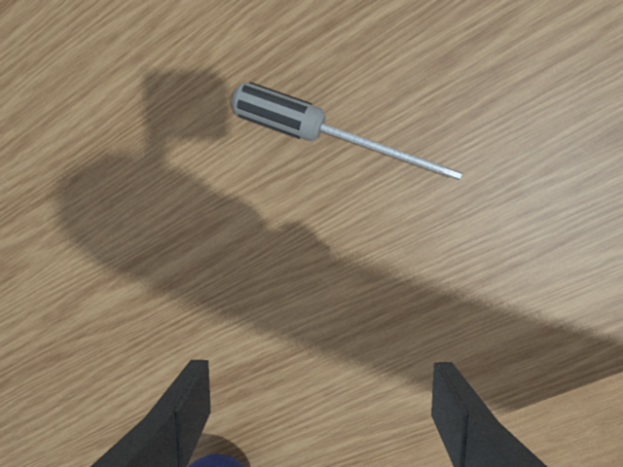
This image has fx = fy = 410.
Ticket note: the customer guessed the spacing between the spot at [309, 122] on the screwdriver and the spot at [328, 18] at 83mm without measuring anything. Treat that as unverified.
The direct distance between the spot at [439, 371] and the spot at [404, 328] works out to 139mm.
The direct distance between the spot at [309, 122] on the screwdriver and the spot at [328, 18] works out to 63mm.
